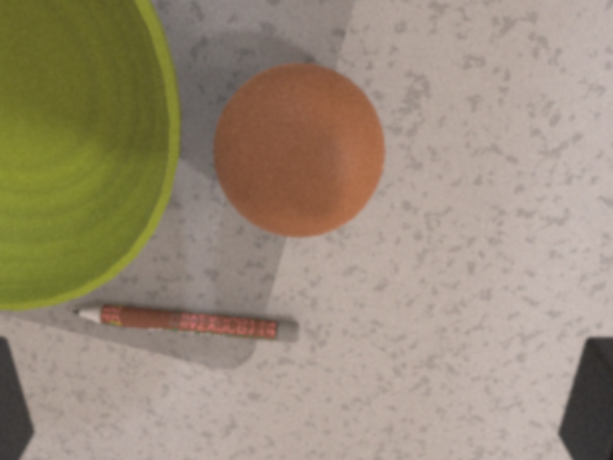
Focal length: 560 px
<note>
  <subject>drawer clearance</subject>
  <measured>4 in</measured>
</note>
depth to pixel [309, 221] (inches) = 7
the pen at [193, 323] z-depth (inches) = 10
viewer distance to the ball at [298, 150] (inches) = 6
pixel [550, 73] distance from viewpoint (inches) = 8
